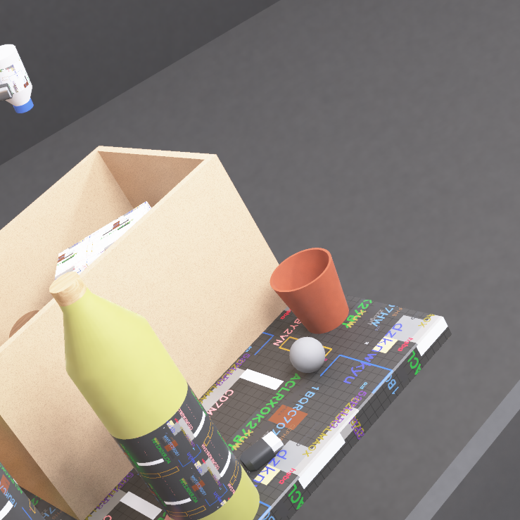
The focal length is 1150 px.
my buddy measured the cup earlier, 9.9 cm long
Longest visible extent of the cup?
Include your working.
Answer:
True size: about 9.9 cm (your figure)
So the length is 9.9 cm.
